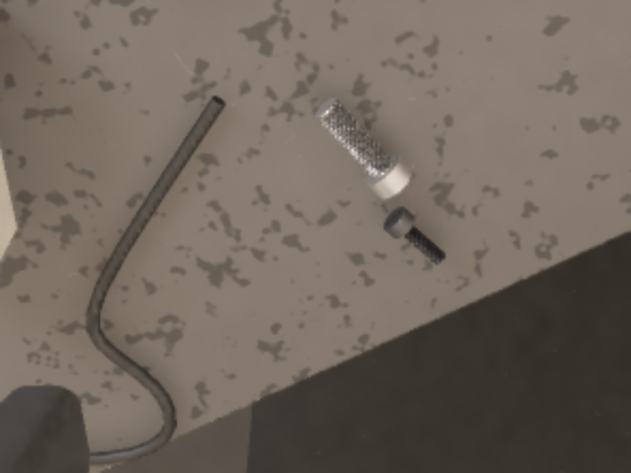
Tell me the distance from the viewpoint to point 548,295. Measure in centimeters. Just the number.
88
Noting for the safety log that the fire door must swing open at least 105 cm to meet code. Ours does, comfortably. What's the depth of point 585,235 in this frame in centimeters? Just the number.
40
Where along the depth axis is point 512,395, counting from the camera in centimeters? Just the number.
81
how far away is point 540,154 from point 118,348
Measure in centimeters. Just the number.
19
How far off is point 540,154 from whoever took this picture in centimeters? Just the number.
38
